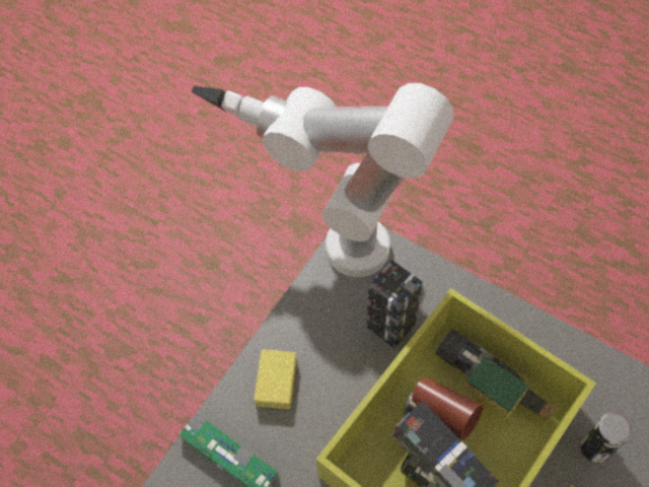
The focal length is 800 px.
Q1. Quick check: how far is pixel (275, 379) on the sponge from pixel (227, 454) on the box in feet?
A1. 0.5 feet

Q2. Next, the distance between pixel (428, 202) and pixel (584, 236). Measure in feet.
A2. 1.5 feet

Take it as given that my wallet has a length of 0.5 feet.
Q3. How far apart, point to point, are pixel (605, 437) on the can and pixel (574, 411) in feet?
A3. 0.2 feet

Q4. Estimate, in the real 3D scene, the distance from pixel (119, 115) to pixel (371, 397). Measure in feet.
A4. 5.3 feet

